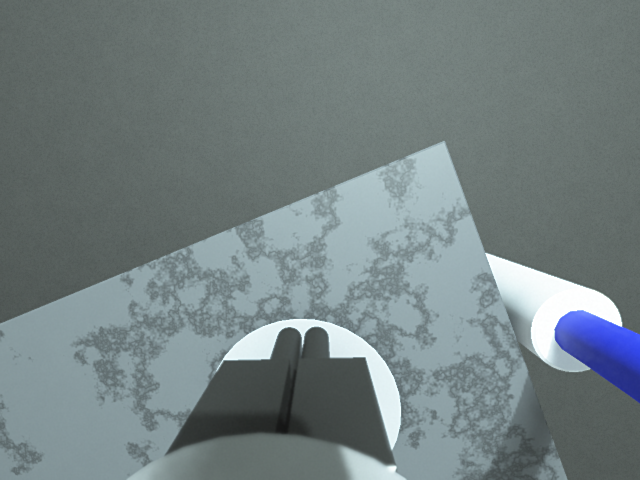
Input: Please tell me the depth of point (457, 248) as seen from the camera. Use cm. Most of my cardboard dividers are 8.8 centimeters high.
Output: Approximately 36.1 centimeters.
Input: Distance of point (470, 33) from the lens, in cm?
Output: It's 108 centimeters away.
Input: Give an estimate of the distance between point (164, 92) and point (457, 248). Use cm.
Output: ~116.2 centimeters
